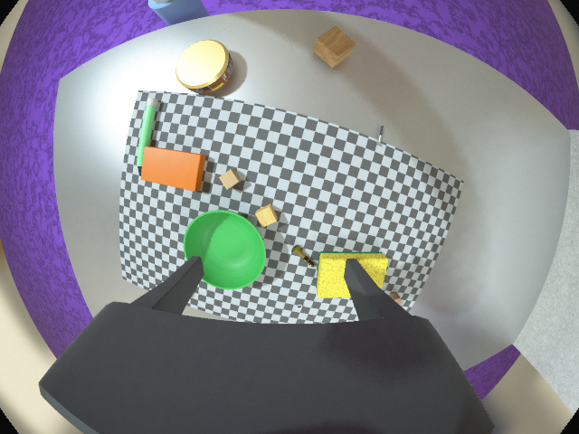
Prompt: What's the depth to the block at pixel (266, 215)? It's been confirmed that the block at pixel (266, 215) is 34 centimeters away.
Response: You said it's 34 centimeters.

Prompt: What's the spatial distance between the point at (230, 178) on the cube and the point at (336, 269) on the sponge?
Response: Straight line: 23.2 centimeters.

